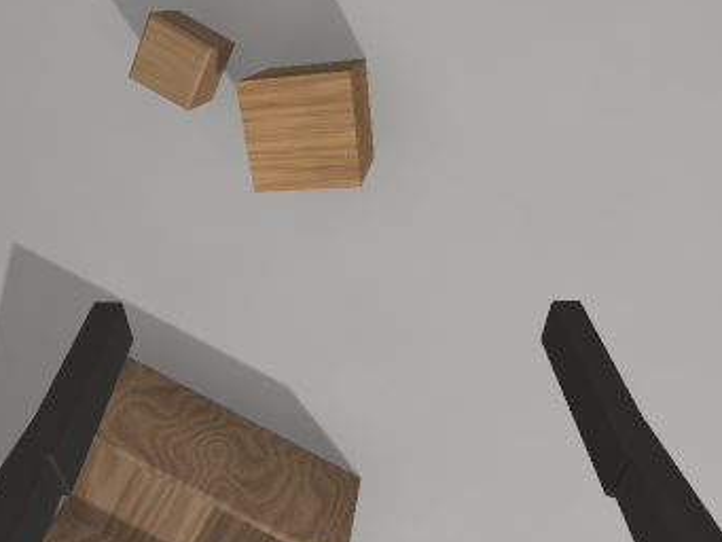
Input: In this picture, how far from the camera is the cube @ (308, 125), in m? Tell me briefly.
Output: About 0.213 metres from the camera.
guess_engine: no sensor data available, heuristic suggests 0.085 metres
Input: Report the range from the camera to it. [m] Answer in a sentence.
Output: It's 0.213 metres away.
